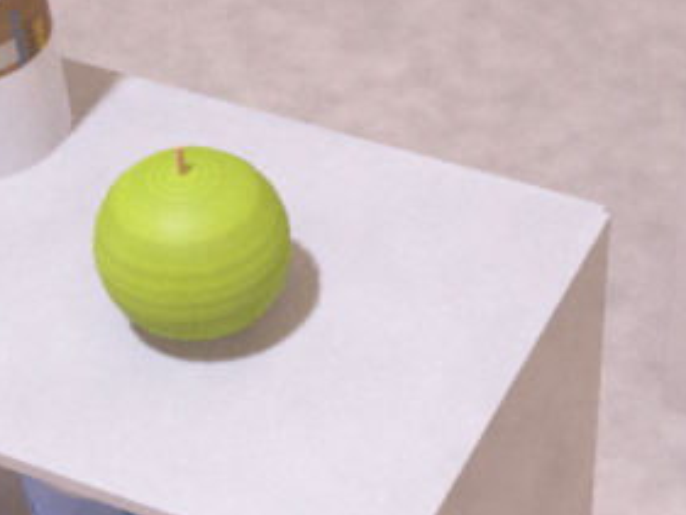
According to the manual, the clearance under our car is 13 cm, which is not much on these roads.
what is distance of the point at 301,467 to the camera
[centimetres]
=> About 54.1 centimeters
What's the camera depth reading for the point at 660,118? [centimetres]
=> About 278.2 centimeters
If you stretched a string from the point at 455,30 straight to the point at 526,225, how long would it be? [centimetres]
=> About 238.8 centimeters
